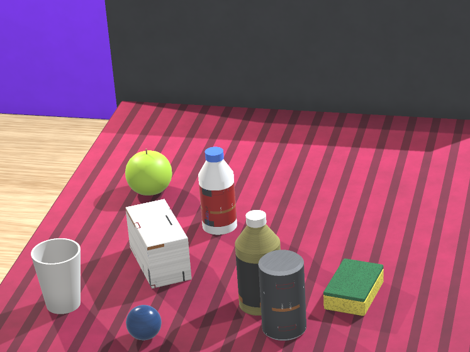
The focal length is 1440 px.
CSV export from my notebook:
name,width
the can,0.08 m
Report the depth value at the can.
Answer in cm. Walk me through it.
Actual size ~ 8.0 cm (your figure)
Edges: (261, 296), (305, 294)
Apparent size = sqrt((305 - 261)**2 + (296 - 294)**2) = 44 px
Depth = focal length * actual size / apparent size = 1440 * 8.0 / 44 = 261.8 cm
